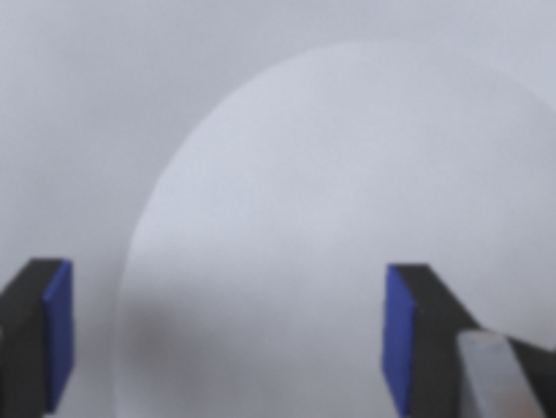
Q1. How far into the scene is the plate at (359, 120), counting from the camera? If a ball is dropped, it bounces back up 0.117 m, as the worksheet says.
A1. roughly 0.193 m

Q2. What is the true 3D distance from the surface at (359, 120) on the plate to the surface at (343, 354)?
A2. roughly 0.055 m

